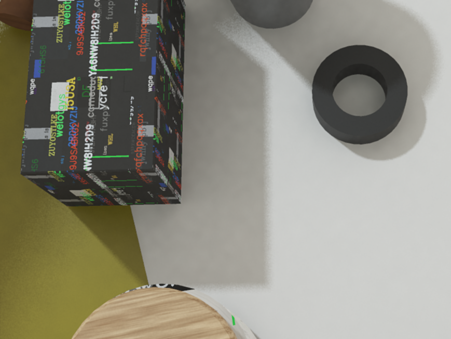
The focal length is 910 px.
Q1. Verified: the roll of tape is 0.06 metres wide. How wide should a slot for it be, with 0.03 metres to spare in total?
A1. 0.09 metres

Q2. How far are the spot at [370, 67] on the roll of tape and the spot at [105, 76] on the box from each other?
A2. 0.171 metres

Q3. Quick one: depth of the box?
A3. 0.499 metres

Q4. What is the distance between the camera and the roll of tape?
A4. 0.579 metres

